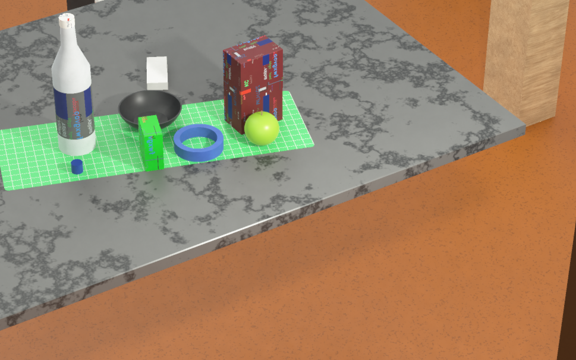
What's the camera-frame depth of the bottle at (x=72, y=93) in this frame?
3.22 metres

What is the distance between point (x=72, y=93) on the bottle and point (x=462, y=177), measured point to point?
1.69 metres

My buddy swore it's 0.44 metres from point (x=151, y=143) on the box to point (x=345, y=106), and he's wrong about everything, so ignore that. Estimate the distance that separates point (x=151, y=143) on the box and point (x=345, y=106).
0.46 metres

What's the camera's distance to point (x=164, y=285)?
4.25 metres

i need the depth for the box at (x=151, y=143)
3.23 metres

